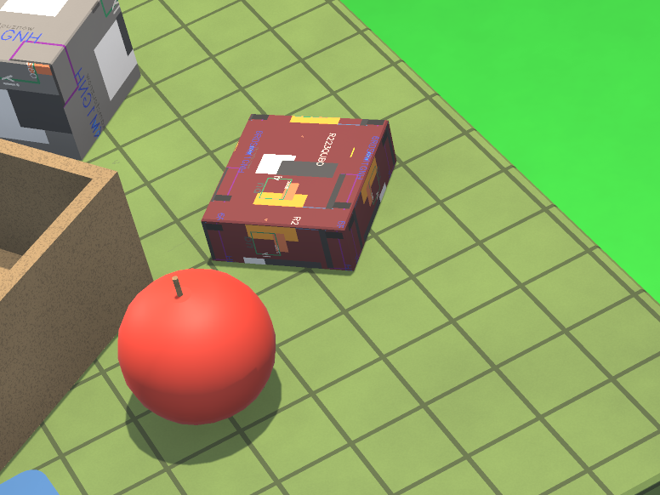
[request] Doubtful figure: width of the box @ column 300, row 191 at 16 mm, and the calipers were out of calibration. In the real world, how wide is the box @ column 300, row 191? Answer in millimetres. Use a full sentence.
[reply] The box @ column 300, row 191 has a width of 80 mm.
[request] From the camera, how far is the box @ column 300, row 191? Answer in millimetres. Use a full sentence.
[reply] The box @ column 300, row 191 is at a depth of 941 mm.
